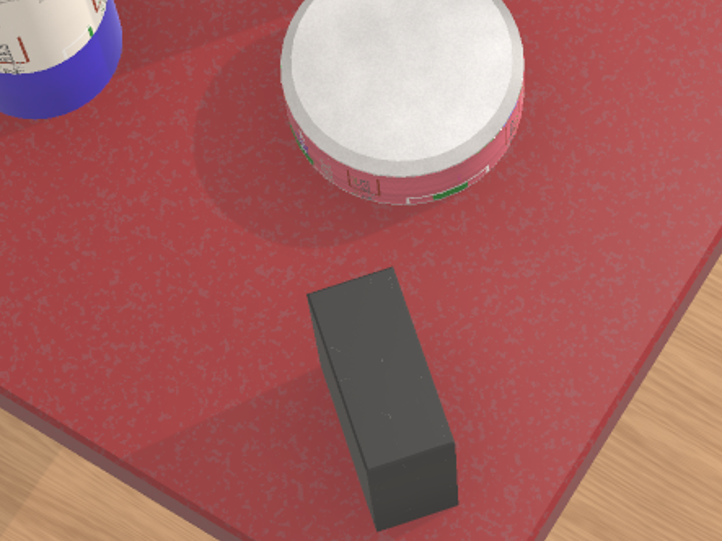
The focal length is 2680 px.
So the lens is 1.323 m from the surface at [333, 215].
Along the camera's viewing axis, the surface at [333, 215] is 1.323 m out.
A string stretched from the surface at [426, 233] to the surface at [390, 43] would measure 0.096 m.
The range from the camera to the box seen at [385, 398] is 1.179 m.
